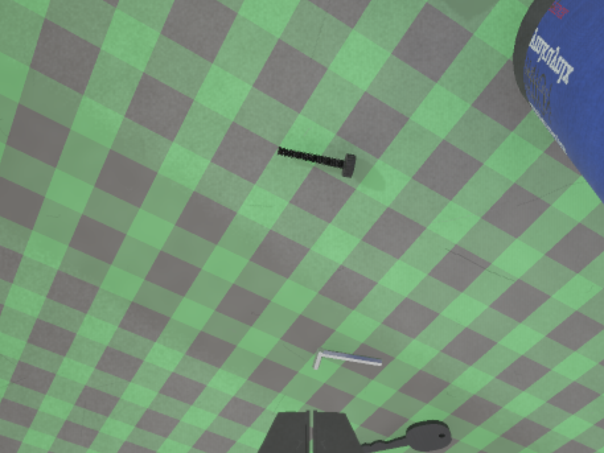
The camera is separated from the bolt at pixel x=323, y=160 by 22.6 cm.
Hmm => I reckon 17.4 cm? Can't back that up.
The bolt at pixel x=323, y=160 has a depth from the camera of 22.6 cm.
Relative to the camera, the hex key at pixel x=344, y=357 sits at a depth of 29.4 cm.
